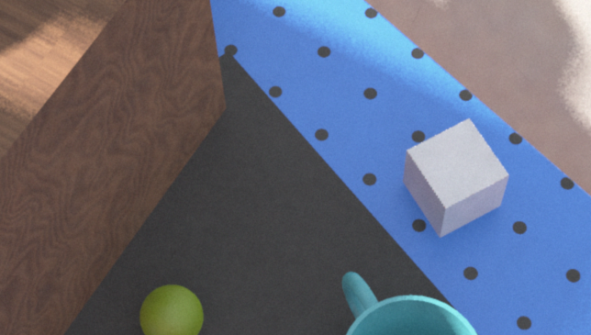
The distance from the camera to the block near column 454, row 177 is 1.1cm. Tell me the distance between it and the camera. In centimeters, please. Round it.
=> That 1.1cm doesn't fit this picture. I'd estimate 88cm.
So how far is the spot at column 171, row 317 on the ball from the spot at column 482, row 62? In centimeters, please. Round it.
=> ~58cm
